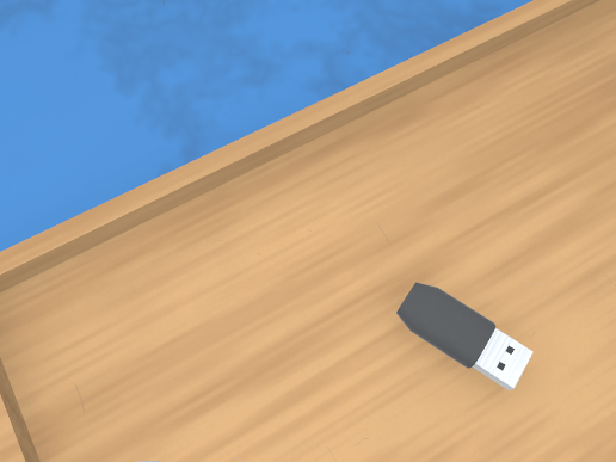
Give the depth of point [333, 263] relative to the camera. ~18.4 cm
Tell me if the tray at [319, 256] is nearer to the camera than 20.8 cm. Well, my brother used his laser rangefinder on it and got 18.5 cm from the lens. yes
